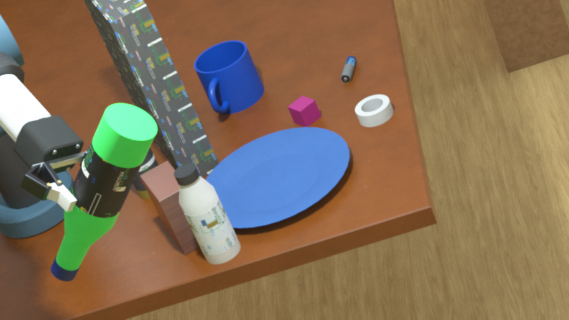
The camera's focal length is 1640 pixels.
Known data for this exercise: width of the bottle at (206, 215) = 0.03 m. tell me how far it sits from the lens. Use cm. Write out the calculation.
True size ≈ 3.0 cm, as given
Edges: (188, 220), (221, 205)
Apparent size = √((221 − 188)² + (220 − 205)²) = 36 px
Distance = focal length × true size ÷ apparent size = 1640 × 3.0 ÷ 36 = 136.7 cm
